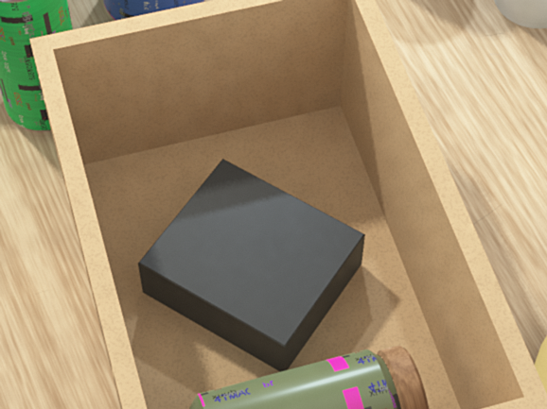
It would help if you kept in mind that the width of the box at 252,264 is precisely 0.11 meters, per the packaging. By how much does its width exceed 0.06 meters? 0.05 meters
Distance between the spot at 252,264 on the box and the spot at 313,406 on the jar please about 0.112 meters
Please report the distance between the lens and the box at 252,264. about 0.799 meters
